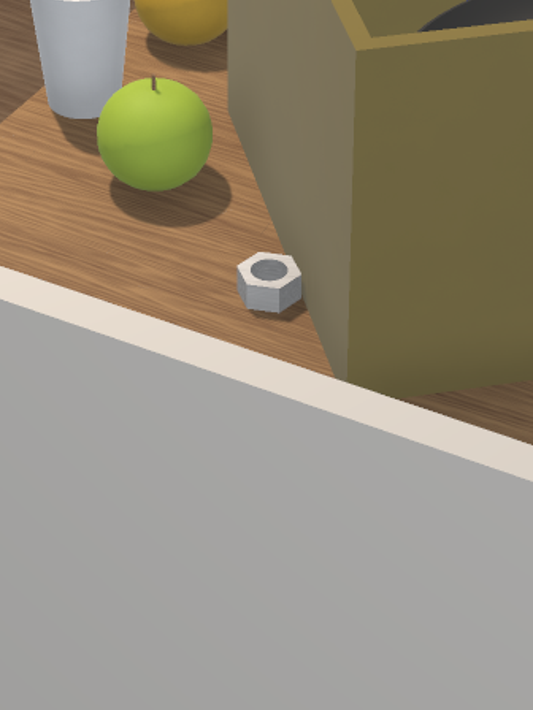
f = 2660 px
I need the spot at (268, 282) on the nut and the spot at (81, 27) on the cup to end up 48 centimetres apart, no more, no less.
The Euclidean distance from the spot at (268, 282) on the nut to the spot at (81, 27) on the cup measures 22.6 centimetres.
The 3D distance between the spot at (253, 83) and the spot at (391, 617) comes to 52.8 centimetres.
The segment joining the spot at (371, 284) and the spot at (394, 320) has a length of 2.8 centimetres.
